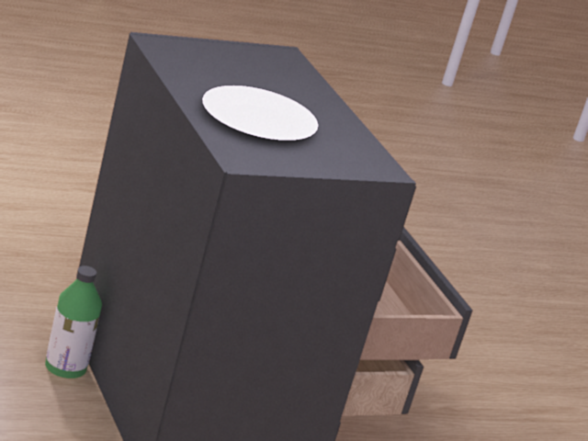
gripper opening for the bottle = 0.07 m
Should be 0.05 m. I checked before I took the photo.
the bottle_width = 0.05 m
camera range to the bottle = 1.82 m
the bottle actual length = 0.14 m
